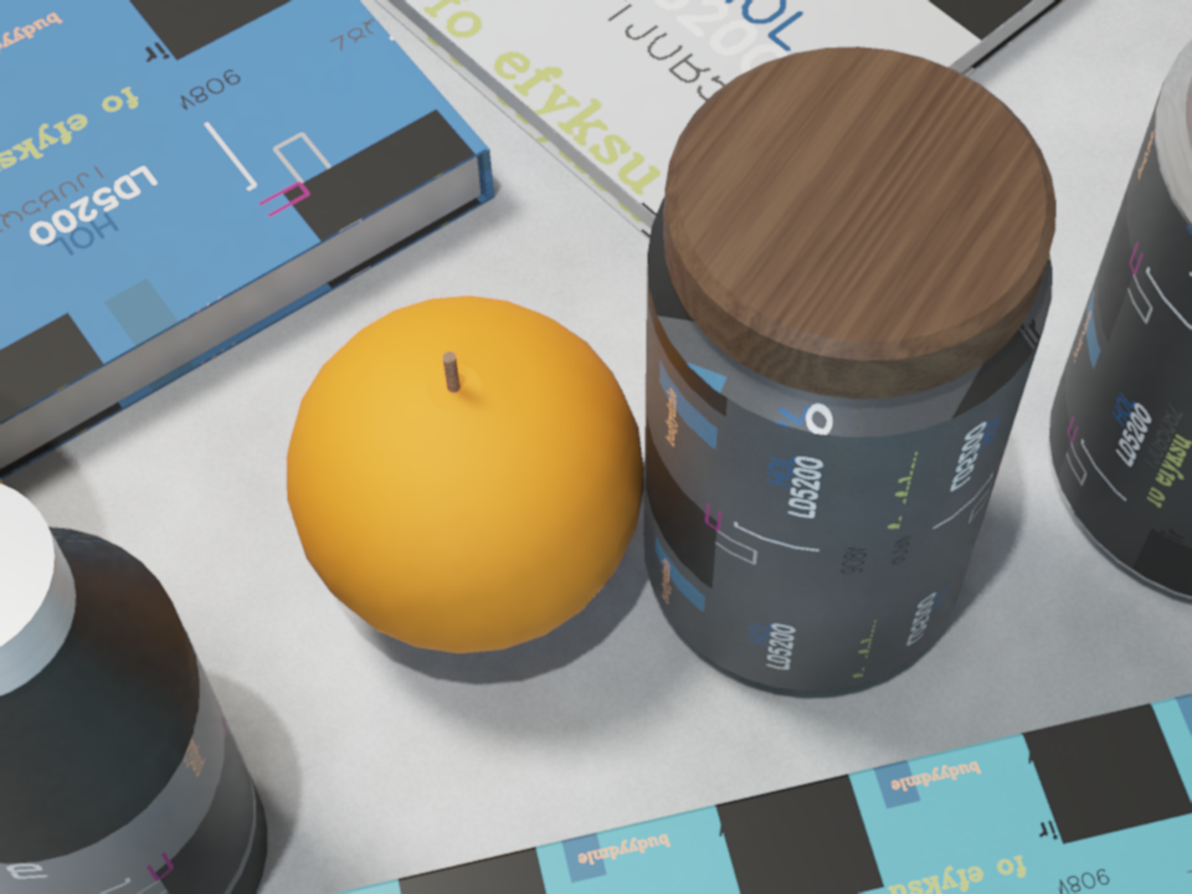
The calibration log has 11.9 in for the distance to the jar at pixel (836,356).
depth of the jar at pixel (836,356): 11.9 in
